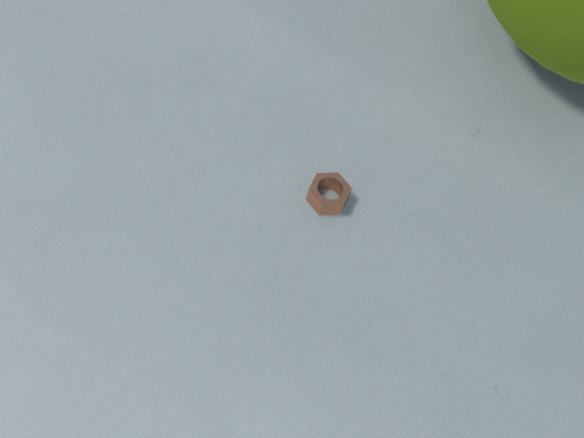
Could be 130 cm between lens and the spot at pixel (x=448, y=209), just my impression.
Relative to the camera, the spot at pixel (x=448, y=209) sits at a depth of 98 cm.
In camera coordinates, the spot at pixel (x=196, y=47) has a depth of 100 cm.
